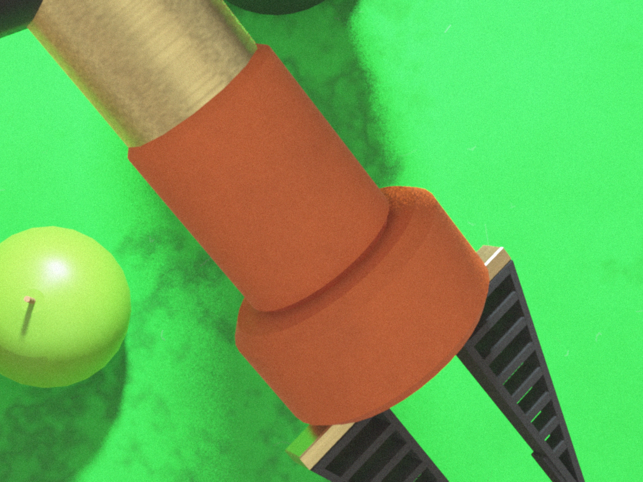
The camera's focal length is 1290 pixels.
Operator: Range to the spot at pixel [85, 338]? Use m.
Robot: 0.536 metres
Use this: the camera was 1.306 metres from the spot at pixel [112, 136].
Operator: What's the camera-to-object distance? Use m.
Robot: 1.306 metres
